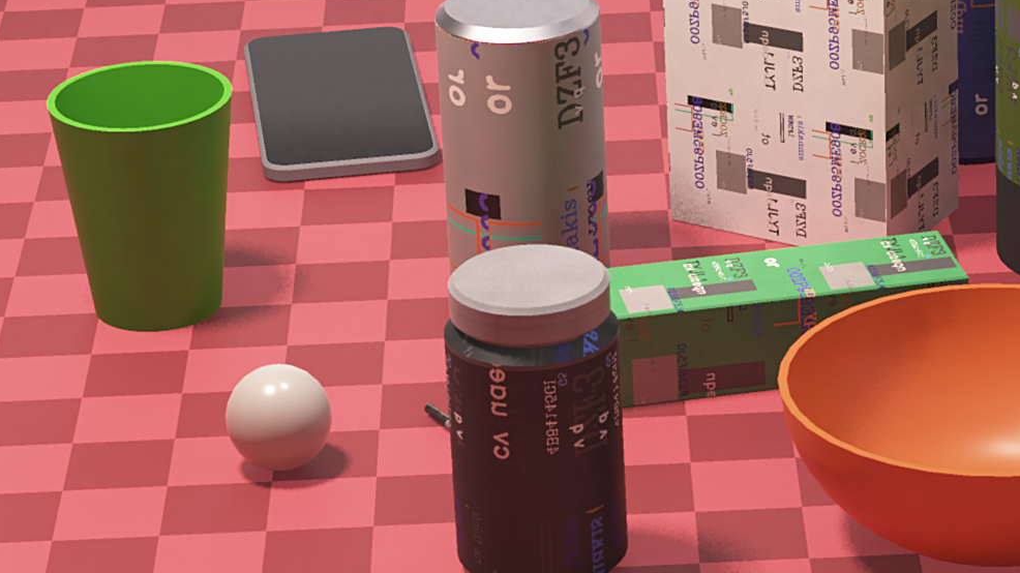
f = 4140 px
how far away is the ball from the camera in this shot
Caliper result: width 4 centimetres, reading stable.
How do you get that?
Physical size ~ 4.0 cm (as stated)
Endpoints: (231, 394), (325, 440)
Size in the image = sqrt((325 - 231)**2 + (440 - 394)**2) = 105 px
Depth = focal length * physical size / size in the image = 4140 * 4.0 / 105 = 157.7 cm
